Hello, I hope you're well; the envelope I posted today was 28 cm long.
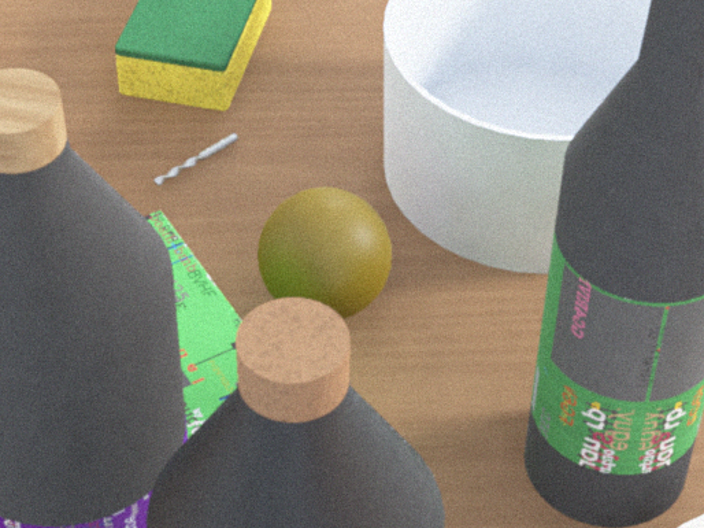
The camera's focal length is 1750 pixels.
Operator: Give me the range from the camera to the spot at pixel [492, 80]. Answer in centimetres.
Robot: 100.8 cm.
